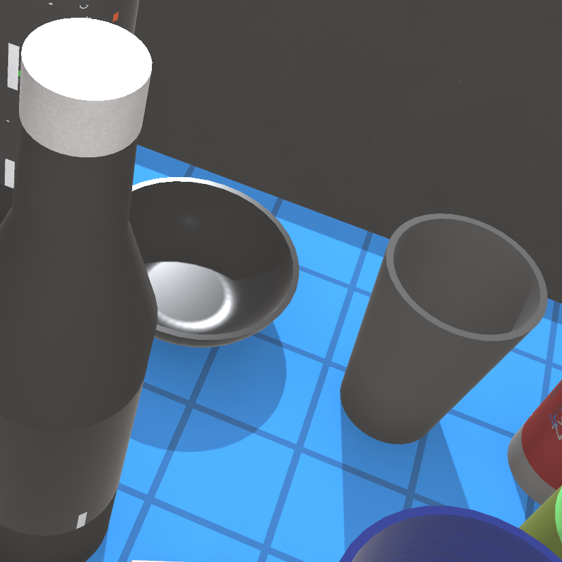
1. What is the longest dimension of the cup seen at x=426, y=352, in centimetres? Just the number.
10.7
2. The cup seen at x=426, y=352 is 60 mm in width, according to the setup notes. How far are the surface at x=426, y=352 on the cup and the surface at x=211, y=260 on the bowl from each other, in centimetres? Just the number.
14.4
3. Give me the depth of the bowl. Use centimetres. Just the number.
48.8
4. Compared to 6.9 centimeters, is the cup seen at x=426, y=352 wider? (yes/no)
No
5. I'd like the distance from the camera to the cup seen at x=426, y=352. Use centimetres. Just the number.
37.4
